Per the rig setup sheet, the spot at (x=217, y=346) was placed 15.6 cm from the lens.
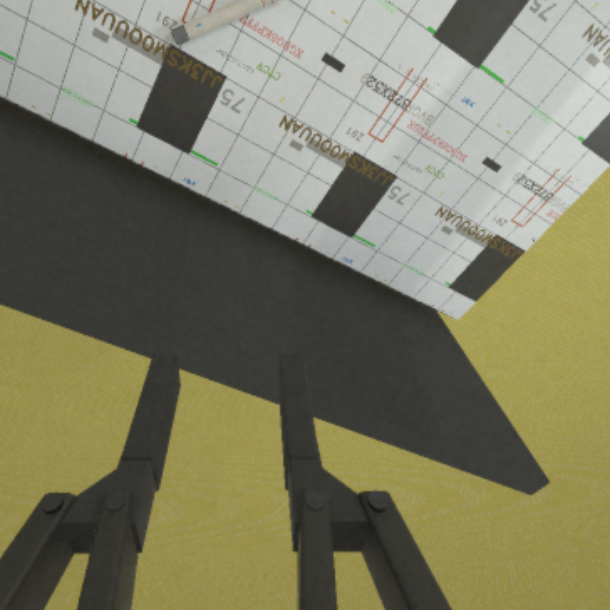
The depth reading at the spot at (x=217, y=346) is 15.6 cm.
